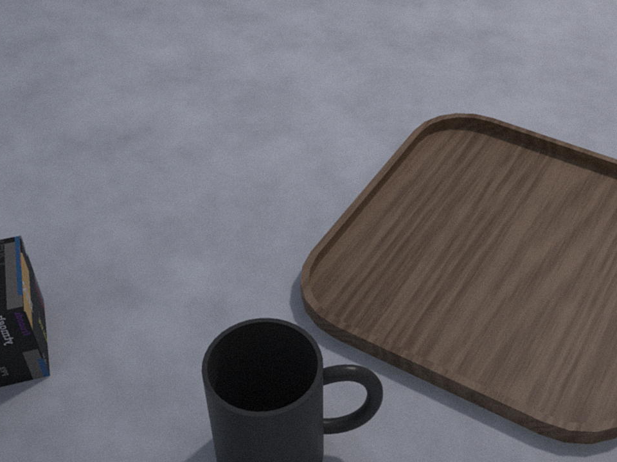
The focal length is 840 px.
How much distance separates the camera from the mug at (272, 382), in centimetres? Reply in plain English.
The range from the camera to the mug at (272, 382) is 54 cm.
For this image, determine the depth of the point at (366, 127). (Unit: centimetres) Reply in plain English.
Measured from the camera, the point at (366, 127) is 78.1 cm away.
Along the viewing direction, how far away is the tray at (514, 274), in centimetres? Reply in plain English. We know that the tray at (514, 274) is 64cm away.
The scene depth at the tray at (514, 274) is 64 cm.
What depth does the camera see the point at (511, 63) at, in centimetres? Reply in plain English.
Relative to the camera, the point at (511, 63) sits at a depth of 85 cm.
